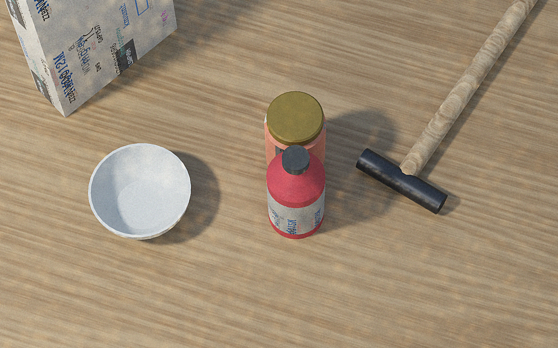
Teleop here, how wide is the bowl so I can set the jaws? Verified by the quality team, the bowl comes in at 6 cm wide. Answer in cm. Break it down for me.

True span = 6.0 cm (given)
No estimate is needed, so the answer is 6.0 cm.
